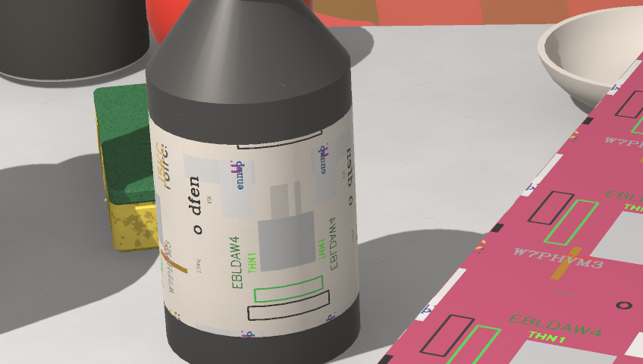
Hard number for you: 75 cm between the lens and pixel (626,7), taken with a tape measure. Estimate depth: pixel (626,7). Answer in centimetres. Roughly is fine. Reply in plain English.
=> From what you told me, 75 cm.
